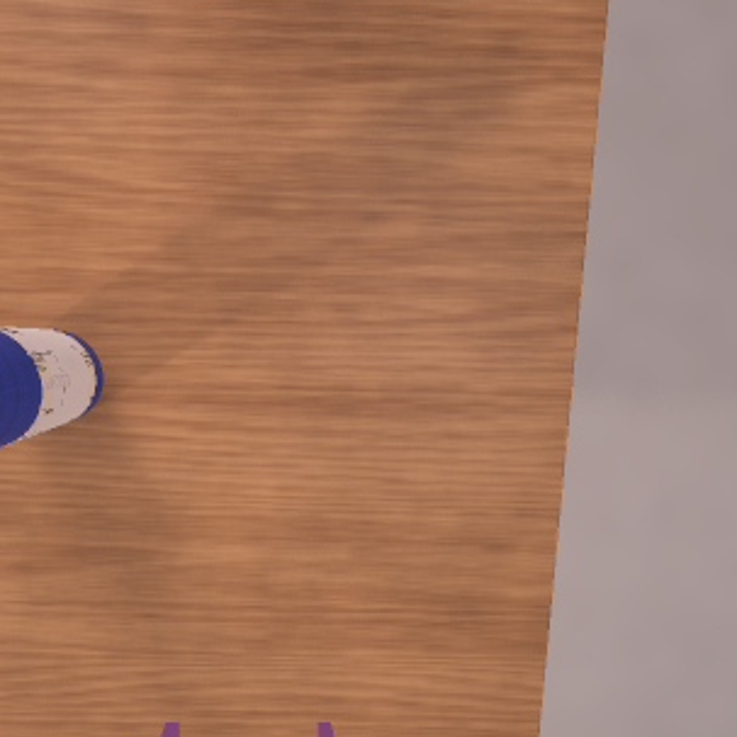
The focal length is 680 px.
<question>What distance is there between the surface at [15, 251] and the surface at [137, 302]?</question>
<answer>2.6 in</answer>
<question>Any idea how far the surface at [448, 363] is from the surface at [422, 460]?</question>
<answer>2.2 in</answer>
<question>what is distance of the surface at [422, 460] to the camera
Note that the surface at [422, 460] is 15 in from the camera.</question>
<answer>15 in</answer>
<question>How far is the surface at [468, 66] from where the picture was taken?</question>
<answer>14.8 in</answer>
